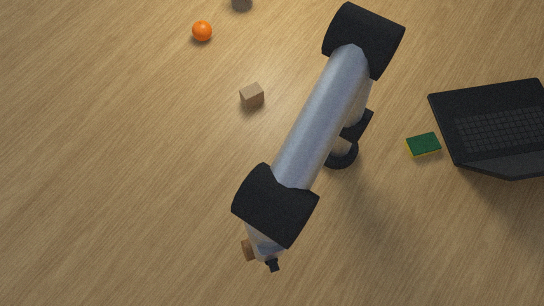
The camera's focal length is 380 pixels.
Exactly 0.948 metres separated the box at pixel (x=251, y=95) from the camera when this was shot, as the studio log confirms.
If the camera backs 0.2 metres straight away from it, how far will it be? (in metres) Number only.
1.148

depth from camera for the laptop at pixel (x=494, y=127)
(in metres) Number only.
0.937

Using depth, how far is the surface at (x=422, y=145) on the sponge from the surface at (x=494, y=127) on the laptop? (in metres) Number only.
0.198

